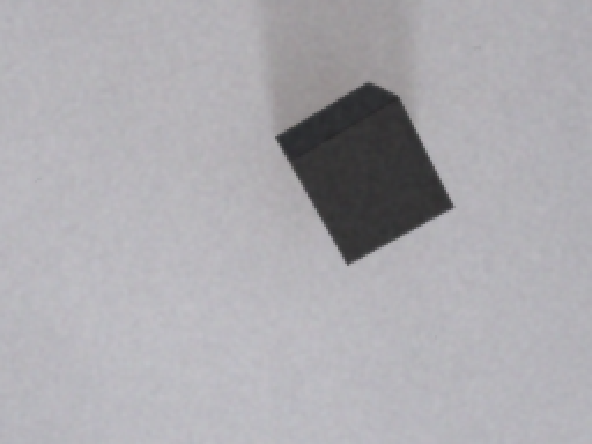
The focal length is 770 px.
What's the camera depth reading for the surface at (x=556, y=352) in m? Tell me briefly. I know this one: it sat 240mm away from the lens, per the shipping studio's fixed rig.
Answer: The depth is 0.24 m.
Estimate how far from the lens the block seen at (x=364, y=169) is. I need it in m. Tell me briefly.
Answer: 0.183 m from the camera.
